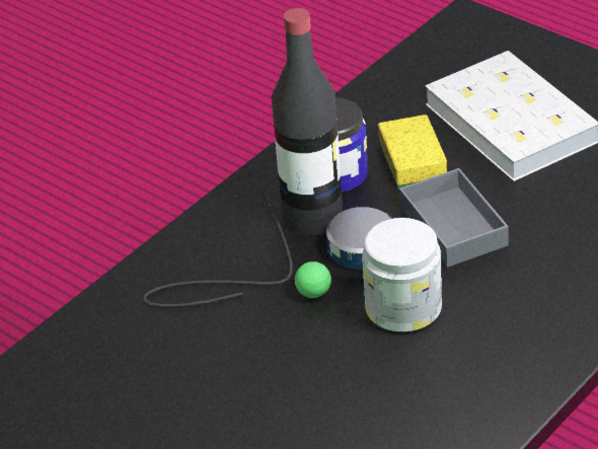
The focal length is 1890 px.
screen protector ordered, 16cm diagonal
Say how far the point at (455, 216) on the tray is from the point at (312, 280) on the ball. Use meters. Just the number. 0.23
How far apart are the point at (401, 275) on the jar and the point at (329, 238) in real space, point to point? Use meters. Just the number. 0.17
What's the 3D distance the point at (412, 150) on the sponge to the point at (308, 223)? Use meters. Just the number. 0.18
